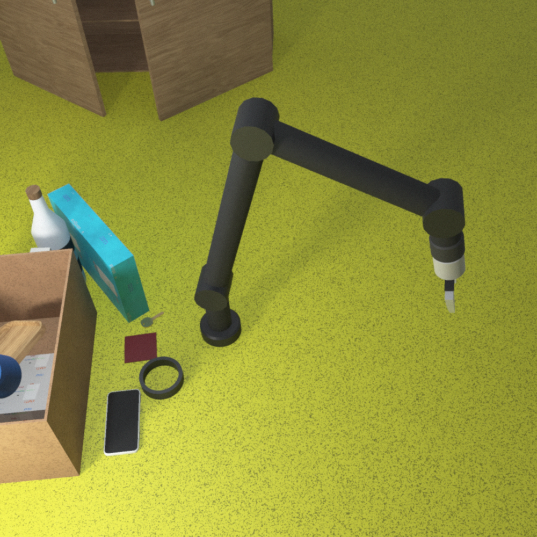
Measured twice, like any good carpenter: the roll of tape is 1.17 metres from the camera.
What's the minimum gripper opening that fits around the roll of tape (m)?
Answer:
Approximately 0.07 metres
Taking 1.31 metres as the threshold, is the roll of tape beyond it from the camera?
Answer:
No
